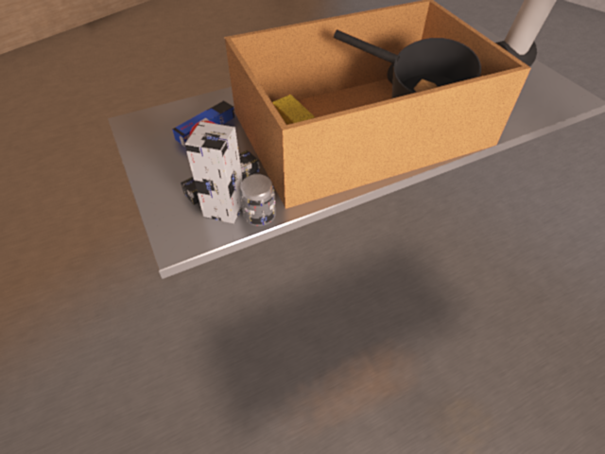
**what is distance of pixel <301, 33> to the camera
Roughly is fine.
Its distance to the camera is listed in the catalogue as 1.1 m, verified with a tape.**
1.1 m.

